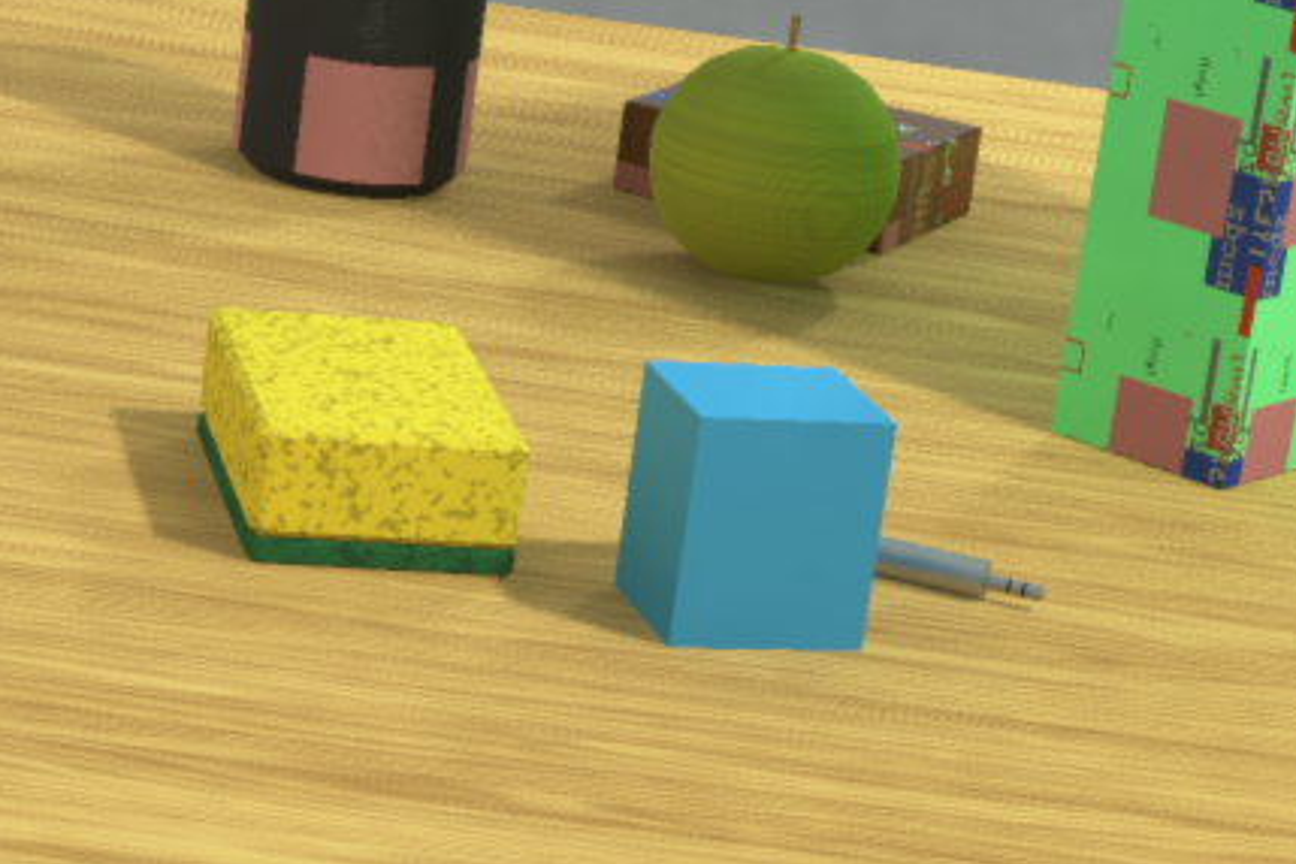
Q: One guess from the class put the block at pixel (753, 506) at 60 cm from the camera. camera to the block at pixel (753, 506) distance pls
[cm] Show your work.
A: Real size ≈ 5.7 cm
Opposite edges: (629, 492), (881, 526)
Size in pixels = √((881 - 629)² + (526 - 492)²) = 254 px
Focal length ≈ 4640 px
Depth = focal length × real size / size in pixels = 4640 × 5.7 / 254 = 104.1 cm
